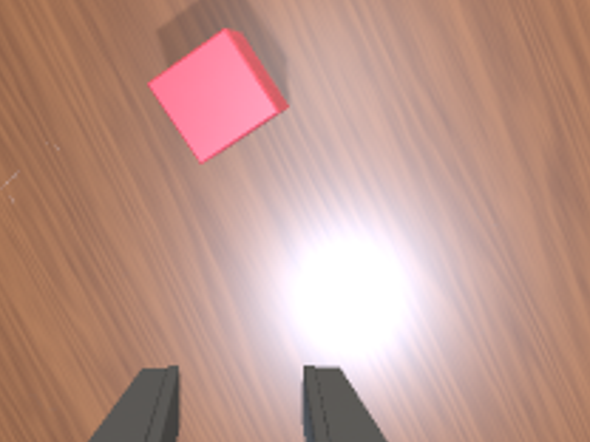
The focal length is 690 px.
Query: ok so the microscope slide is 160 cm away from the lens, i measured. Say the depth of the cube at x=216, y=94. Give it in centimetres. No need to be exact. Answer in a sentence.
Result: I'd estimate 32 cm.
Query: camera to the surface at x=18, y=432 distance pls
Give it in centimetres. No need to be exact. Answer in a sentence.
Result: The surface at x=18, y=432 sits about 42 cm away.
